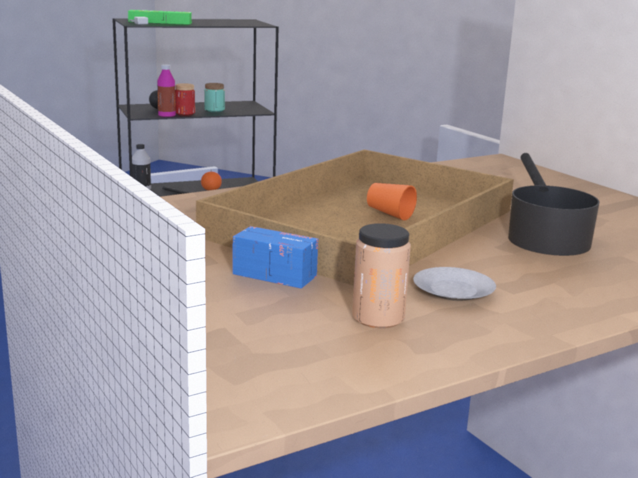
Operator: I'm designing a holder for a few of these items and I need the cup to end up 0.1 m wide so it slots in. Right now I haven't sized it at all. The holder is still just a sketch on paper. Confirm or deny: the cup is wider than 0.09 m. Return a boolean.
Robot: false
